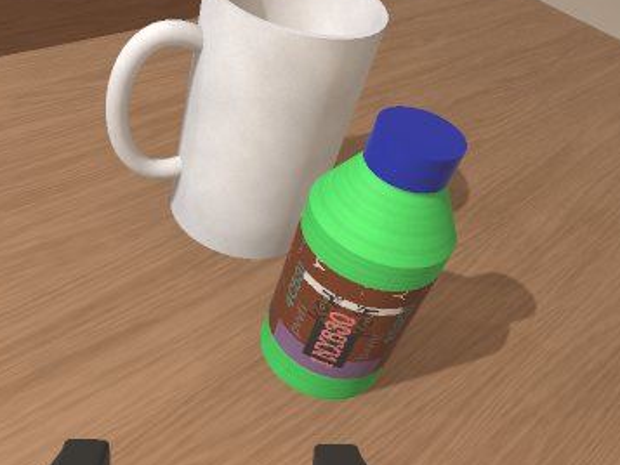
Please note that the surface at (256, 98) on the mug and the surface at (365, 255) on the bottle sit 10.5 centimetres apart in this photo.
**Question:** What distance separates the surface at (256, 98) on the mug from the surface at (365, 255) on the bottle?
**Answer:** The answer is 10.5 centimetres.

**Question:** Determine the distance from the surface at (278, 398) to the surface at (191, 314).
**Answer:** It comes to 6.6 centimetres.

